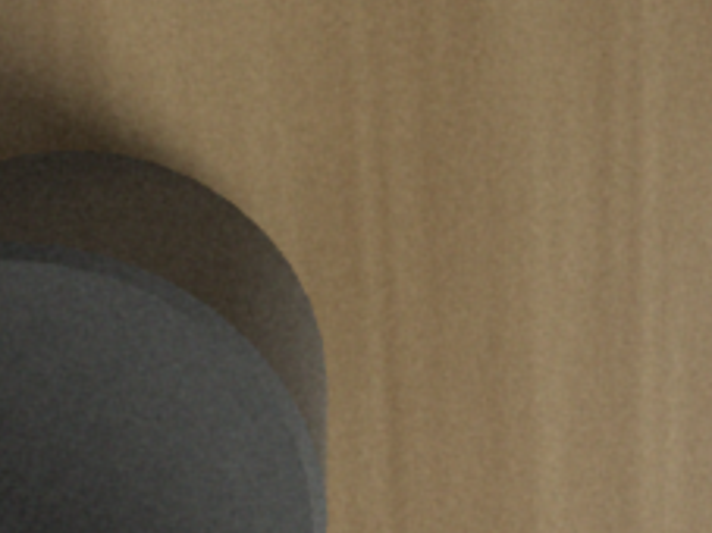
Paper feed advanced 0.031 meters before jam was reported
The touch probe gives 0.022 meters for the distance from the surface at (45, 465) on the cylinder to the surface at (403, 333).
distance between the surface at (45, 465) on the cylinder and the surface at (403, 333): 0.022 meters
